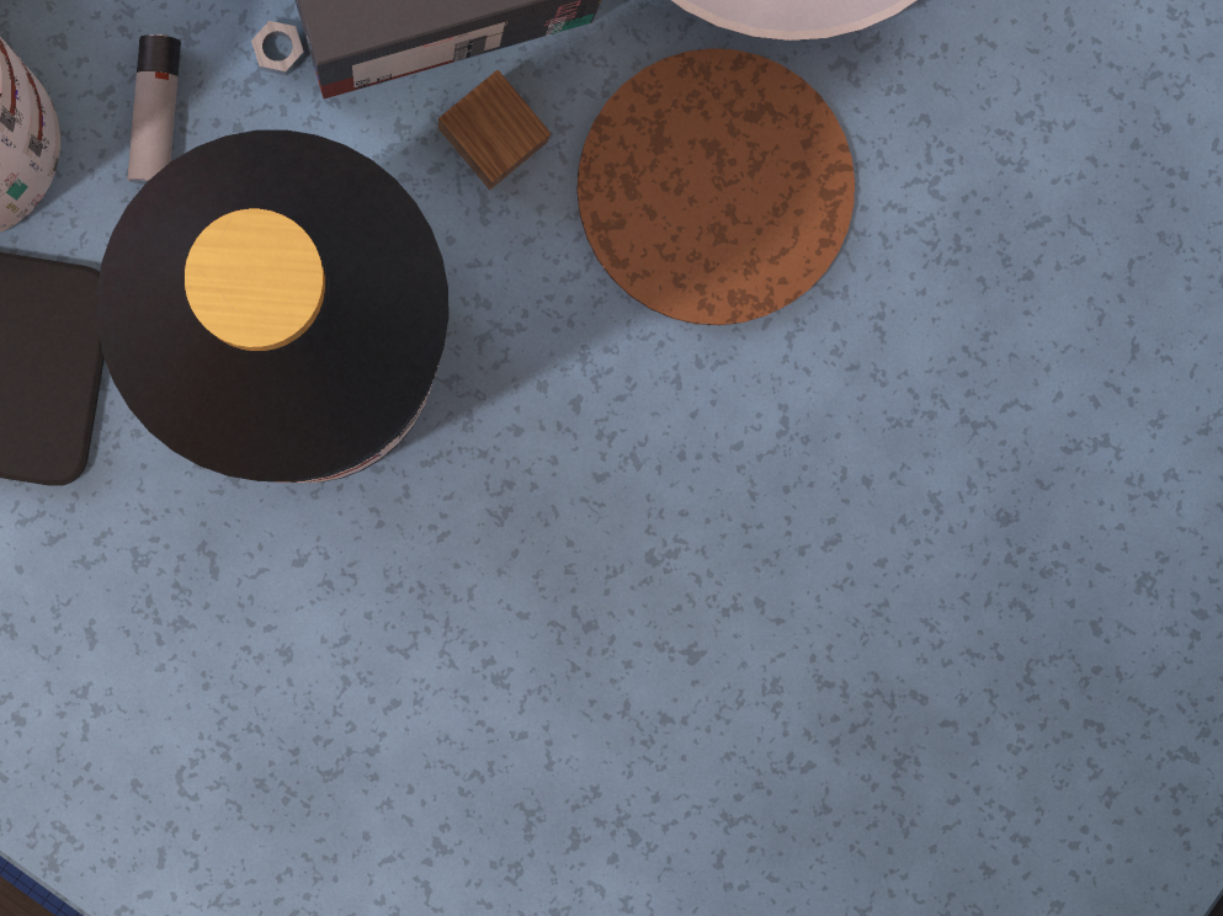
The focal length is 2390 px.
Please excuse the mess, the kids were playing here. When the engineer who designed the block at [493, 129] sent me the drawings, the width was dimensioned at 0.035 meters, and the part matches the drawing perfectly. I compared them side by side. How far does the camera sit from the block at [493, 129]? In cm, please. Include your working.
Actual size ≈ 3.5 cm (given)
Opposite edges: (462, 155), (525, 103)
Size in pixels = √((525 - 462)² + (155 - 103)²) = 82 px
Depth = focal length · actual size / size in pixels = 2390 · 3.5 / 82 = 102.0 cm
